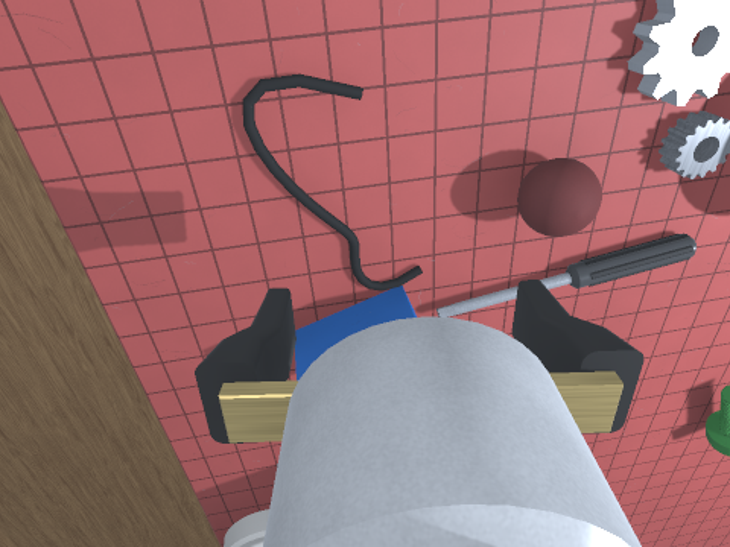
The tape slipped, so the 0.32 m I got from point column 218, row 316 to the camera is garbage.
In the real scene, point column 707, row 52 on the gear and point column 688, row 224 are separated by 0.108 m, point to point.
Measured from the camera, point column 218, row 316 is 0.276 m away.
